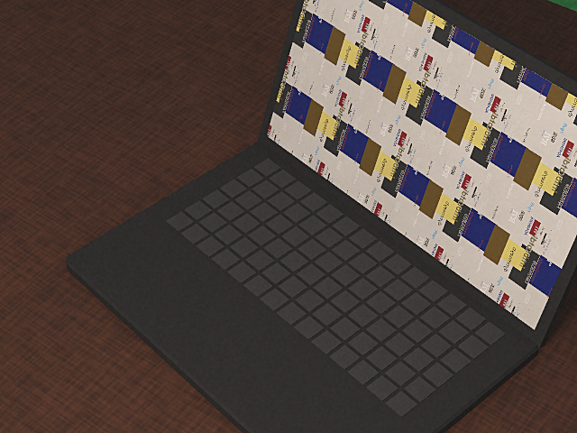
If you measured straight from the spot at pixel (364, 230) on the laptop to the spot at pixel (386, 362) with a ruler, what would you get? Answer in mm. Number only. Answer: 134
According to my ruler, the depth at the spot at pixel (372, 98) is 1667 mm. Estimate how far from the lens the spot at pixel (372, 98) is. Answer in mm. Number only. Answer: 1667
